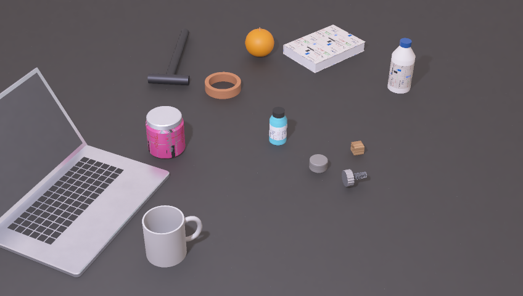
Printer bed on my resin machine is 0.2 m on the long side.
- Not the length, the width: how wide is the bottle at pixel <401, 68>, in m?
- ~0.06 m
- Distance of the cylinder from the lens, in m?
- ~1.64 m
